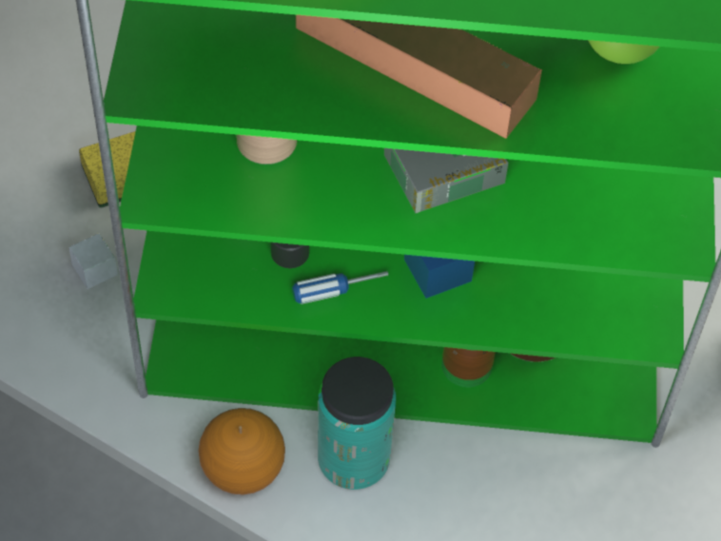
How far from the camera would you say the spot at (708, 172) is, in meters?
1.36 m
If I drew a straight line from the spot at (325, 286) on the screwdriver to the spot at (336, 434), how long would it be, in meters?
0.14 m
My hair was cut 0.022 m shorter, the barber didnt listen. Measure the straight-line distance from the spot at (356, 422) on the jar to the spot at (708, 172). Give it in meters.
0.41 m
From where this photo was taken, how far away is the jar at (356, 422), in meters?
1.59 m
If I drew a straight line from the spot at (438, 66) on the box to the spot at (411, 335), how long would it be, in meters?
0.34 m
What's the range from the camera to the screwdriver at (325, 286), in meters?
1.62 m
